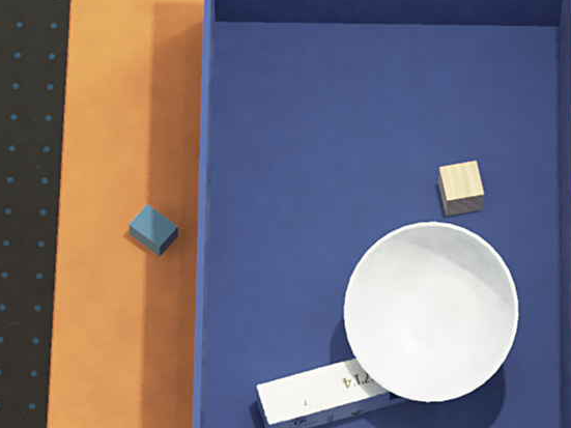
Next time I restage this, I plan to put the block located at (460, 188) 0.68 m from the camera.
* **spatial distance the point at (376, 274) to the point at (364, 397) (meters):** 0.13
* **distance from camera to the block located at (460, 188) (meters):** 4.92
